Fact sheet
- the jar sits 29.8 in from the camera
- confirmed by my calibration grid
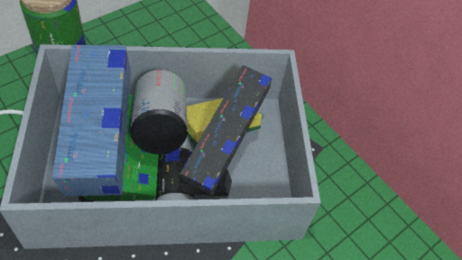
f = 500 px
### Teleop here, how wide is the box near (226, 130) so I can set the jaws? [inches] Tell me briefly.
1.9 in

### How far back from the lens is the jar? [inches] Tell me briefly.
It's 29.8 in away.

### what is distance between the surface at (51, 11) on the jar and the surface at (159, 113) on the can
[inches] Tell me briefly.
Straight line: 10.5 in.

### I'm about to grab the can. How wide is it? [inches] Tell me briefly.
2.7 in

